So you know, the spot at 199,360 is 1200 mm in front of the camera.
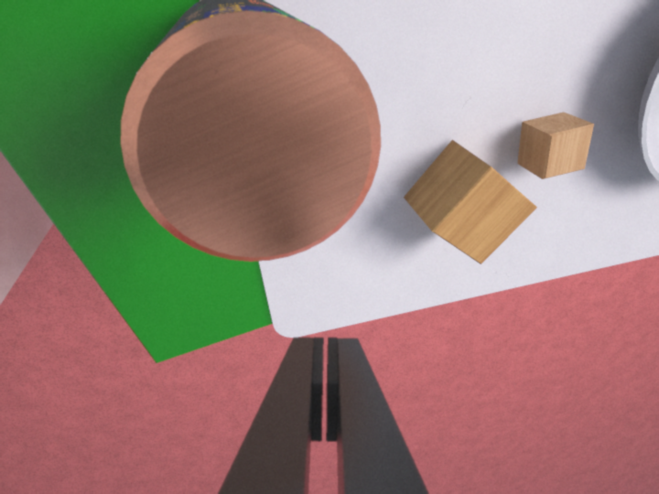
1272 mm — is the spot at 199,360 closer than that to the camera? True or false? true
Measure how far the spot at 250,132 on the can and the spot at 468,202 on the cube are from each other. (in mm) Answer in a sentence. I get 128 mm.
